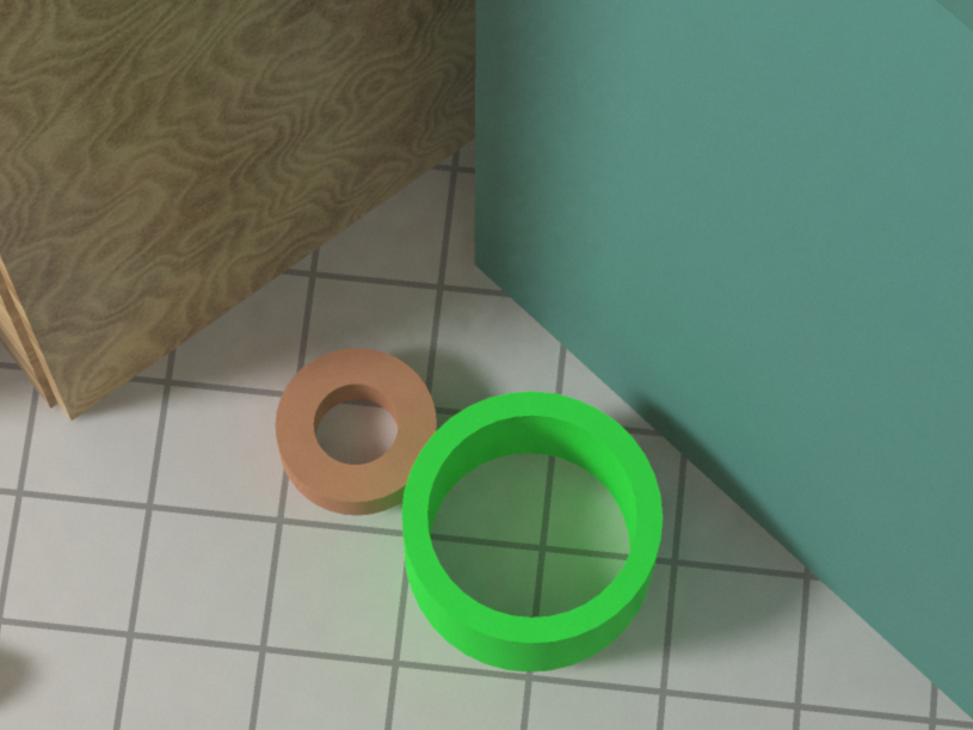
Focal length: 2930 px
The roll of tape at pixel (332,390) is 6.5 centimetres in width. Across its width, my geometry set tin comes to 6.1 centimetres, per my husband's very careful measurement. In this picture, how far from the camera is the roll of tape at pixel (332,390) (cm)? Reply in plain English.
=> 126.8 centimetres.
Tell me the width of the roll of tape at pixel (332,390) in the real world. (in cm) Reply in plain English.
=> According to the information above, 6.5 centimetres.
